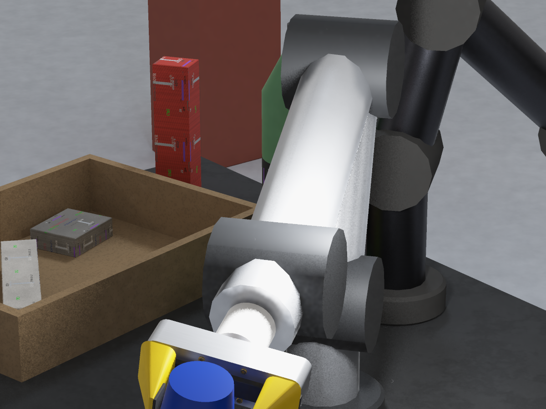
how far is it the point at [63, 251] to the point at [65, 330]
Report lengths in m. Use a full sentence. The direct distance between the point at [63, 251] and the point at [65, 330] works out to 0.29 meters.
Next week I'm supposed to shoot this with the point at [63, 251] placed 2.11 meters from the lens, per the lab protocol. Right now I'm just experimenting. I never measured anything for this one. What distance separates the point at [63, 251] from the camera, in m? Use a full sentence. The distance between the lens and the point at [63, 251] is 2.14 meters.
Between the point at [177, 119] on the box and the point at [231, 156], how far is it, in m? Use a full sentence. In the real scene, the point at [177, 119] on the box and the point at [231, 156] are separated by 2.4 meters, point to point.
